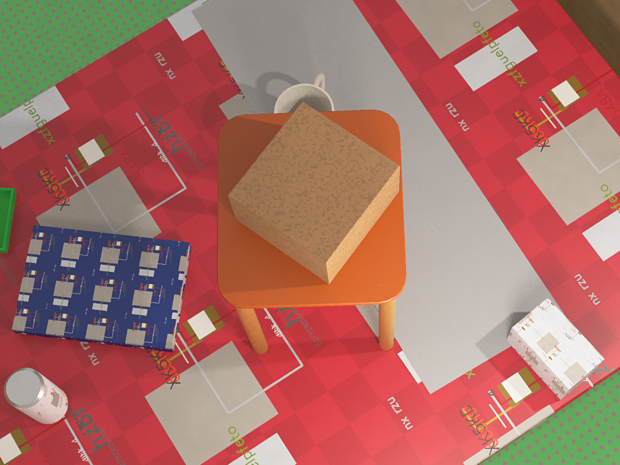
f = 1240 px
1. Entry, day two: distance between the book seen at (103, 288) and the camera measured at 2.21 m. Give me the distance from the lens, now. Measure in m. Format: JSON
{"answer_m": 2.21}
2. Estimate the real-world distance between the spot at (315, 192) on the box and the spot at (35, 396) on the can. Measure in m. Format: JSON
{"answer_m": 0.62}
